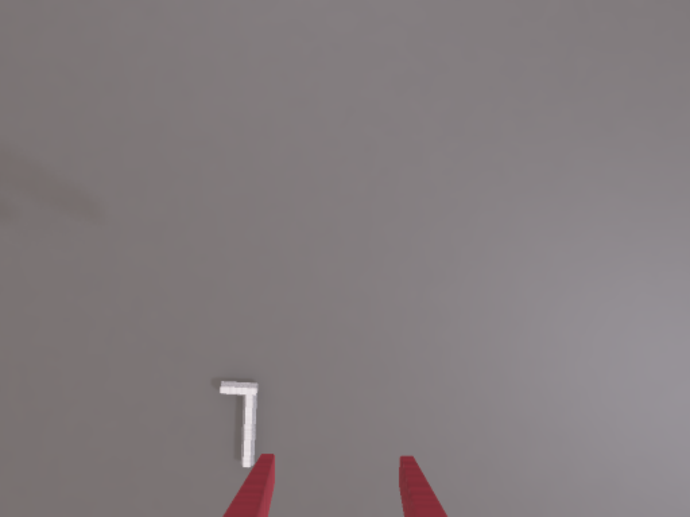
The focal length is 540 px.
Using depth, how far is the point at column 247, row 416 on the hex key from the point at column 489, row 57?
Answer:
0.189 m
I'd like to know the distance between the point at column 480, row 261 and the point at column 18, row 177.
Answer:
0.203 m
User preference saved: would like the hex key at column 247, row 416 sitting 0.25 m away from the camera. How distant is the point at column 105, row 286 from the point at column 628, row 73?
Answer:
0.244 m
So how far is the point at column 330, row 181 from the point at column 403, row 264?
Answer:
0.049 m
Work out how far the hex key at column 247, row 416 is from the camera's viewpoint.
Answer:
0.245 m
